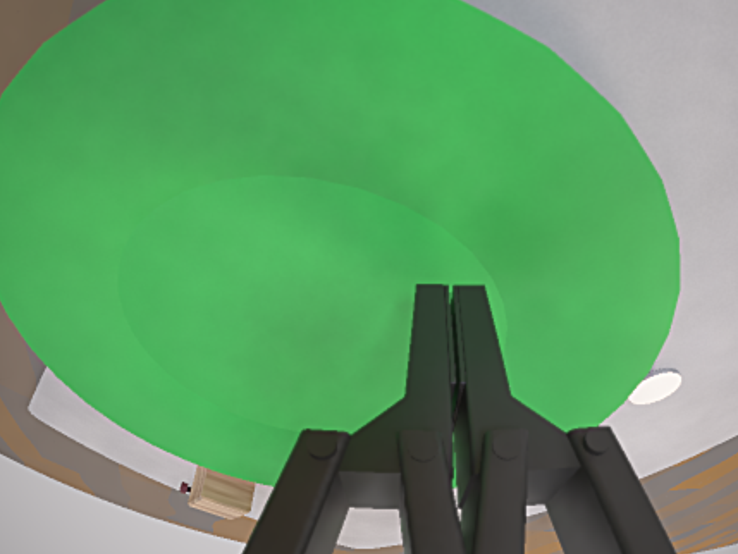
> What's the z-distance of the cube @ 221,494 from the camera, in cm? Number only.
19.1
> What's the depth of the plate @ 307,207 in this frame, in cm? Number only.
9.4
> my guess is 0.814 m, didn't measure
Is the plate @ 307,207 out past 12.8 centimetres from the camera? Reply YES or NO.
NO
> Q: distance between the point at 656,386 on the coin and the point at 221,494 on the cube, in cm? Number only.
18.8
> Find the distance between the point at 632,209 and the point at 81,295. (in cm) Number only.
13.8
